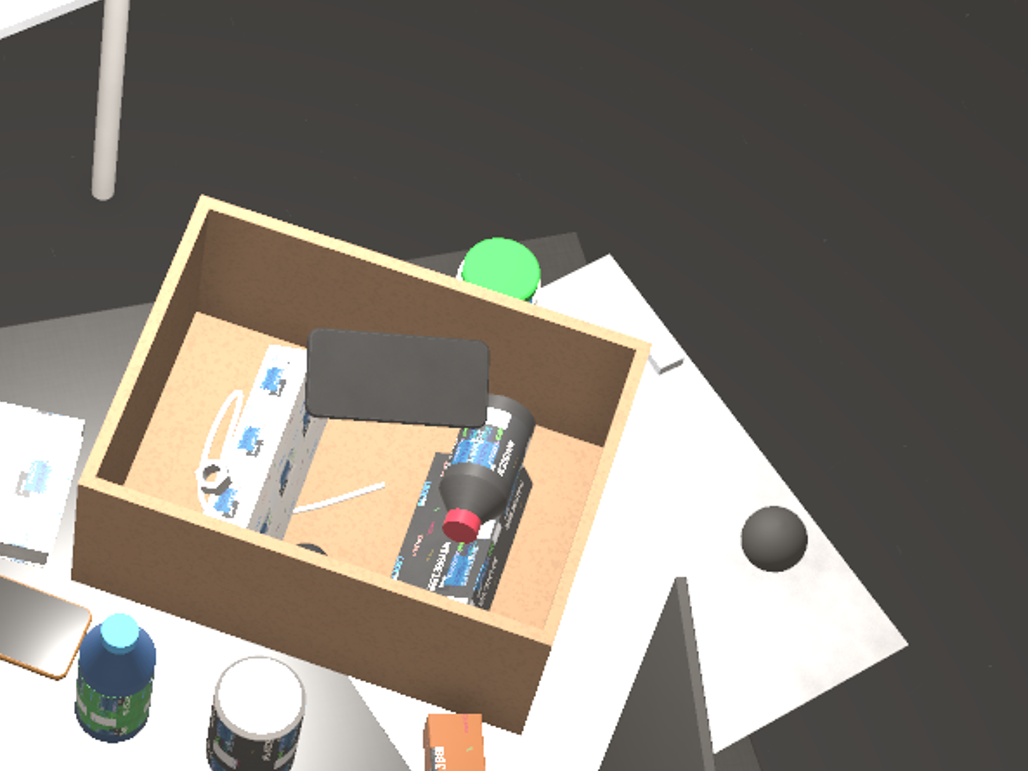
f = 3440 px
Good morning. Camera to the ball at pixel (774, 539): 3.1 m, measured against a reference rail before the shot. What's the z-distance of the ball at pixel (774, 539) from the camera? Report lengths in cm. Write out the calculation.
Distance ≈ 310.0 cm (your figure)
Answer: 310.0 cm
